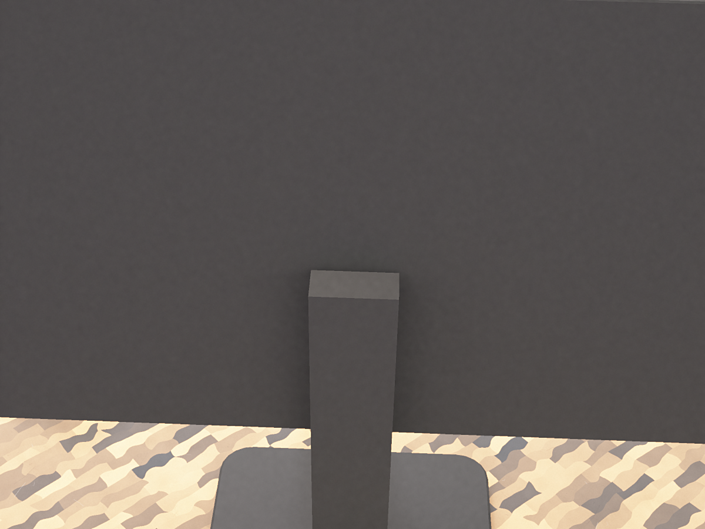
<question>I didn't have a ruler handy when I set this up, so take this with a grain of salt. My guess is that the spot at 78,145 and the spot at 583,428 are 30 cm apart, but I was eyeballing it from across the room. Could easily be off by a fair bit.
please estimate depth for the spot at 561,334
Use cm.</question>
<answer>73.3 cm</answer>
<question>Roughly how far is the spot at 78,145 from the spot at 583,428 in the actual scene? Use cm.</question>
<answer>39.3 cm</answer>
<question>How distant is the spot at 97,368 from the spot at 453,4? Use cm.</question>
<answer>35.6 cm</answer>
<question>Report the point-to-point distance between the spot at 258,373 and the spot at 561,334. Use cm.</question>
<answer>20.4 cm</answer>
